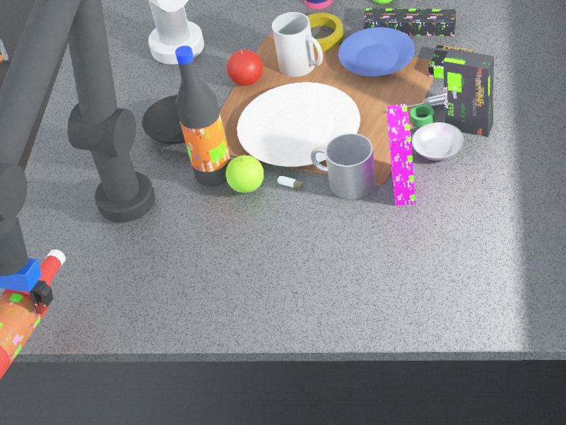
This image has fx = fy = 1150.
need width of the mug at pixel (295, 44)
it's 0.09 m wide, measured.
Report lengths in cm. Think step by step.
True size ≈ 9.0 cm, as given
No estimate is needed, so the answer is 9.0 cm.
